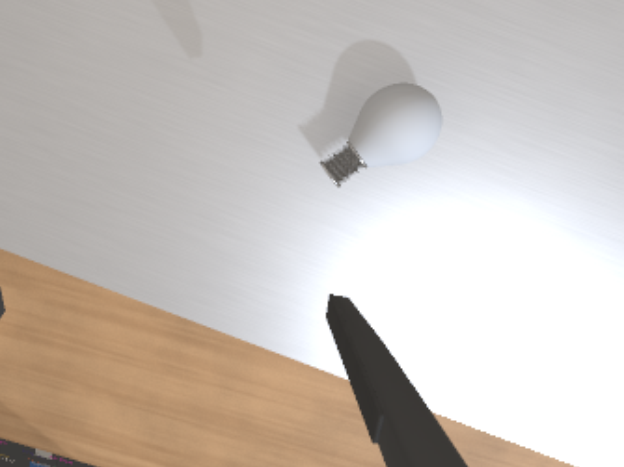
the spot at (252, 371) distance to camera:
218 mm.
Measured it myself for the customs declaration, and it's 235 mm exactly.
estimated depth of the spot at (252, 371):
235 mm.
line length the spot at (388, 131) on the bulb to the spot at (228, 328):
116 mm.
